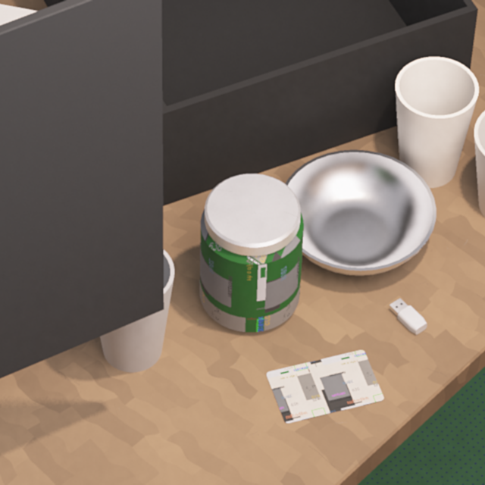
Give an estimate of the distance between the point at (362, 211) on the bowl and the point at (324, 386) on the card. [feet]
About 0.6 ft
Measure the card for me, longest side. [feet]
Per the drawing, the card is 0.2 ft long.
0.2 ft
